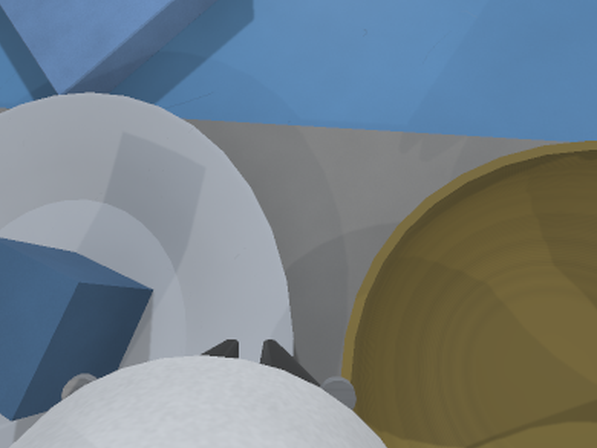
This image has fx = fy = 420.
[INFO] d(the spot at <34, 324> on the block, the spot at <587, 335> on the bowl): 194 millimeters
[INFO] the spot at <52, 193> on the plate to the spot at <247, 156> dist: 105 millimeters
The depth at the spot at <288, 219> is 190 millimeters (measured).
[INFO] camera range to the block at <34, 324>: 147 millimeters
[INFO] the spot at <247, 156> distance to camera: 201 millimeters
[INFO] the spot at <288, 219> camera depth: 190 millimeters
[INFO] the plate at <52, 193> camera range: 215 millimeters
